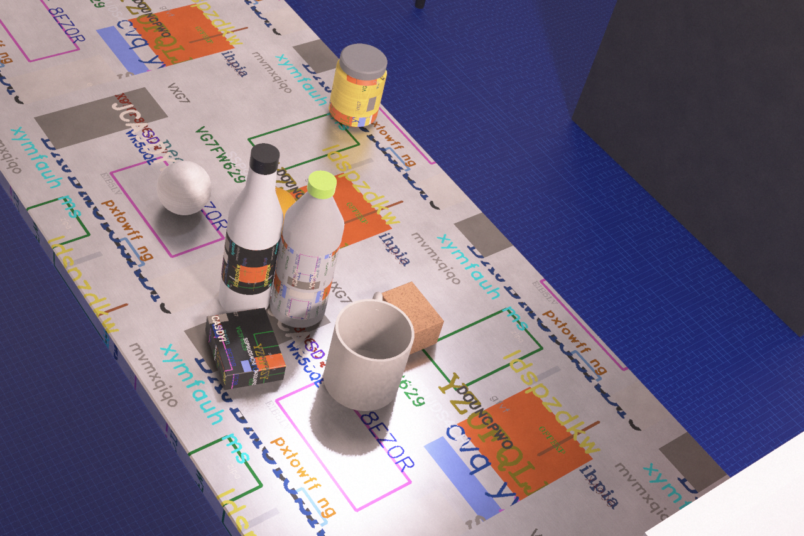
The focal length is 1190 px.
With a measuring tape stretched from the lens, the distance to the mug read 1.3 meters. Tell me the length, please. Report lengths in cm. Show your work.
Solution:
Distance ~ 130.0 cm, as given
Edges: (350, 408), (384, 301)
Span in the image = sqrt((384 - 350)**2 + (408 - 301)**2) = 112 px
Physical span = distance * span in the image / focal length = 130.0 * 112 / 1190 = 12.2 cm
